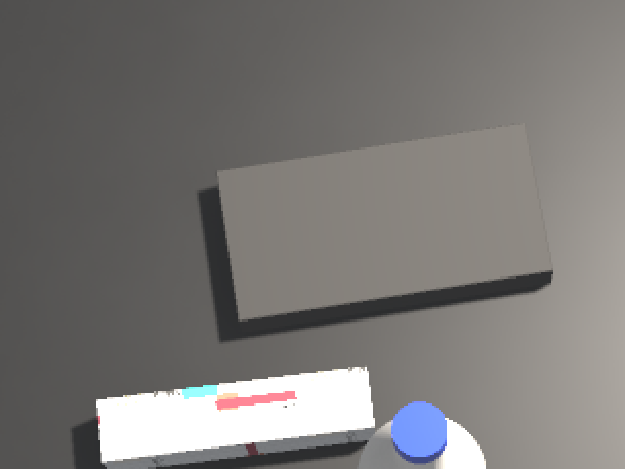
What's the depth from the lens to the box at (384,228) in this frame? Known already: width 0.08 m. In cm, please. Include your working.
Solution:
True span = 8.0 cm (given)
Edge pixels: (371, 146), (397, 305)
Span in pixels = √((397 - 371)² + (305 - 146)²) = 161 px
Focal length ≈ 1930 px
Depth = focal length × true span / span in pixels = 1930 × 8.0 / 161 = 95.9 cm
